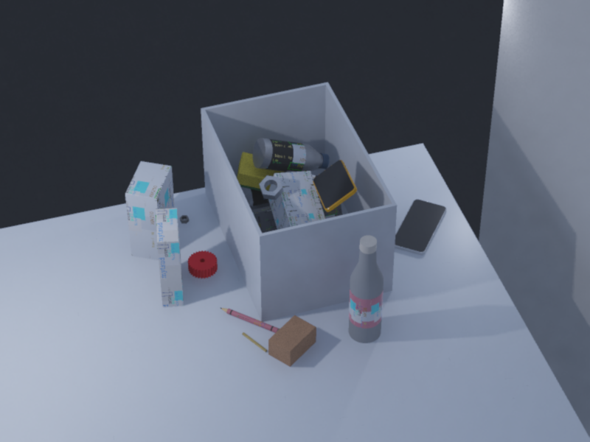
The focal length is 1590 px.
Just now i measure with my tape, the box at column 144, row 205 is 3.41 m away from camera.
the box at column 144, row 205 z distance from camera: 3.41 m
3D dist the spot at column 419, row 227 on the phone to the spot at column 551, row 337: 0.45 m
